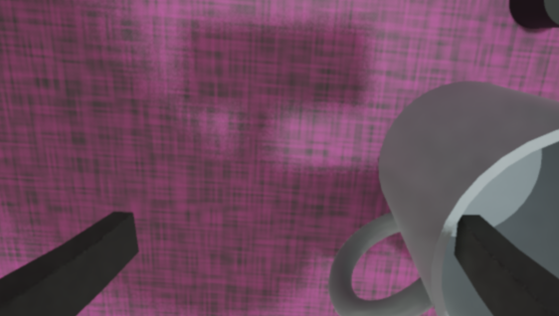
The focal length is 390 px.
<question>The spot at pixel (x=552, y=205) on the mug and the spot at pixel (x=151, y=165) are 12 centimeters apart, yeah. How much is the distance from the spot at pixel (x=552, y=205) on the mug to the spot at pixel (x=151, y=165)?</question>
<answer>12 centimeters.</answer>
